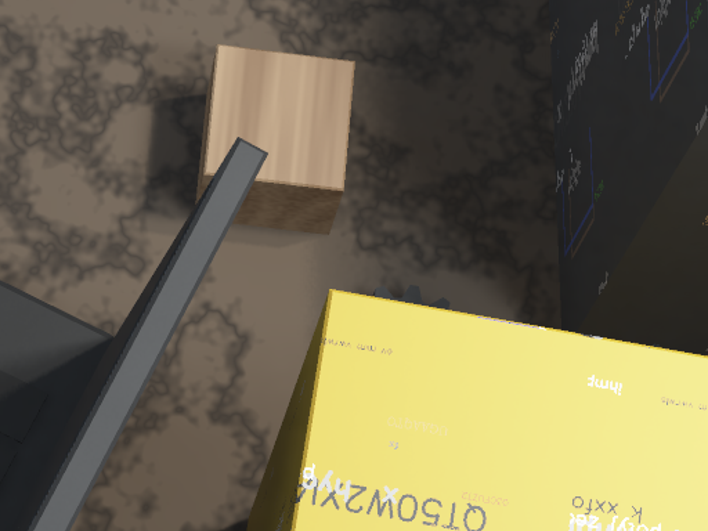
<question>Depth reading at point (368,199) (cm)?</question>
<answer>Roughly 97.4 centimeters.</answer>
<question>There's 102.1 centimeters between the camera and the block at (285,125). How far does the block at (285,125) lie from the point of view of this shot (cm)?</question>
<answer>The stated value is 102.1 centimeters.</answer>
